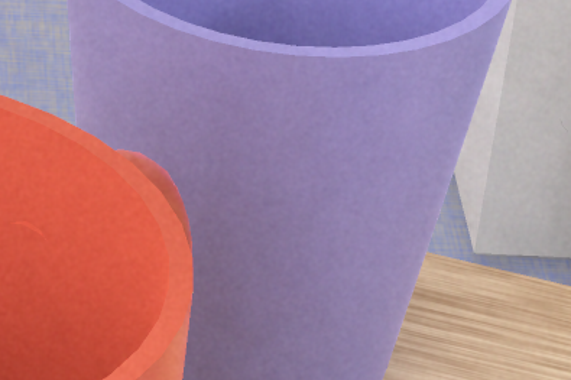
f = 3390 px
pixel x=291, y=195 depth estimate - 21.2 inches.
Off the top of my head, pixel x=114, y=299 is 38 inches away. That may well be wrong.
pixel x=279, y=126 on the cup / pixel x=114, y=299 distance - 3.5 inches.
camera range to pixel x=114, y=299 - 17.7 inches.
